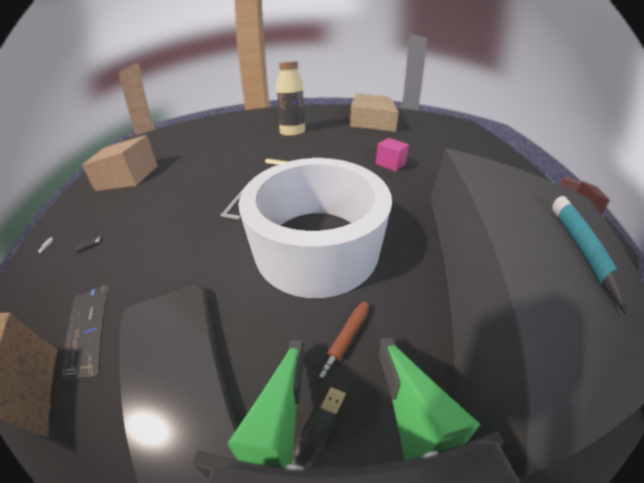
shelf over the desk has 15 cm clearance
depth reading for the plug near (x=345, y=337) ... 12 cm
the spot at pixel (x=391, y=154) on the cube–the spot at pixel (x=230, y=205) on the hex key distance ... 19 cm
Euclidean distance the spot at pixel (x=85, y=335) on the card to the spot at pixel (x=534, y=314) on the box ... 29 cm
